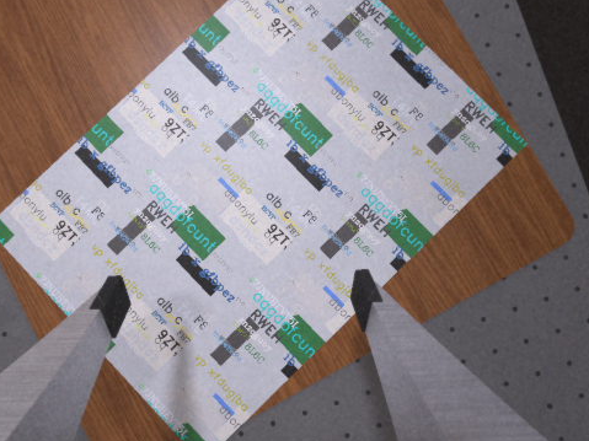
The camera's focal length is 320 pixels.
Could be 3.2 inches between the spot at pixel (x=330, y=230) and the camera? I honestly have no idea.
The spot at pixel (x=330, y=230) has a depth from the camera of 8.3 inches.
